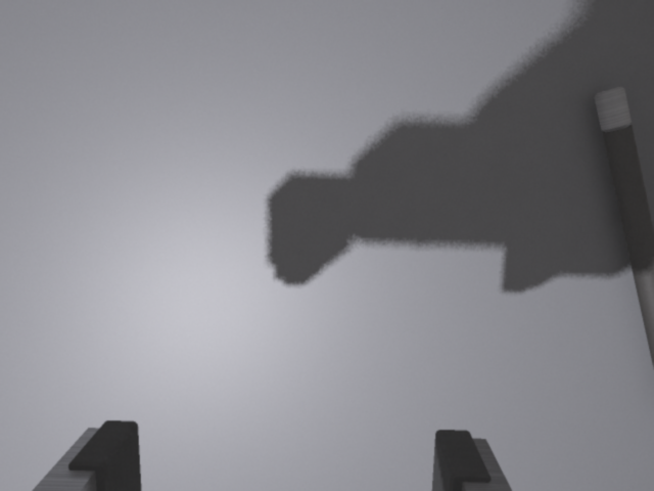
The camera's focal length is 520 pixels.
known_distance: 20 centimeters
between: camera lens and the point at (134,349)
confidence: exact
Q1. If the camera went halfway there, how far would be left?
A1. 10 centimeters

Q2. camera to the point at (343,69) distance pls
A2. 17.8 centimeters

